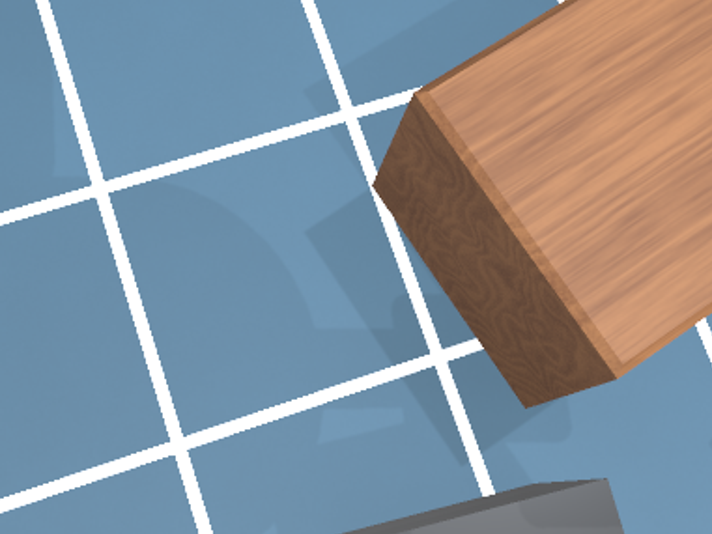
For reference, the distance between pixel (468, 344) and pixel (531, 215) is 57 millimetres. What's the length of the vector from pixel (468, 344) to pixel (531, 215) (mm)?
57 millimetres.
